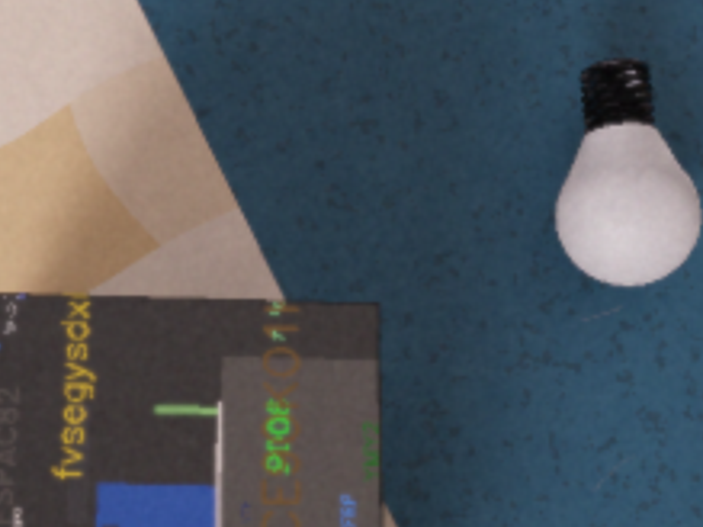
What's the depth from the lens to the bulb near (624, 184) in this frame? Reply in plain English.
30.3 centimetres from the camera.
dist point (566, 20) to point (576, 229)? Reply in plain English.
Looks like 6.7 centimetres.
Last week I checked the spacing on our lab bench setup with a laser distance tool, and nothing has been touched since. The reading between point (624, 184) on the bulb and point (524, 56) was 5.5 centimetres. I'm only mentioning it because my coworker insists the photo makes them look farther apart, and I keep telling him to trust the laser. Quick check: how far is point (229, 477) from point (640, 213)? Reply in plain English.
I get 12.3 centimetres.
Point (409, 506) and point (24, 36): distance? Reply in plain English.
It comes to 14.8 centimetres.
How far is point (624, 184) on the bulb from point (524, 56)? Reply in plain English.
From what you told me, 5.5 centimetres.
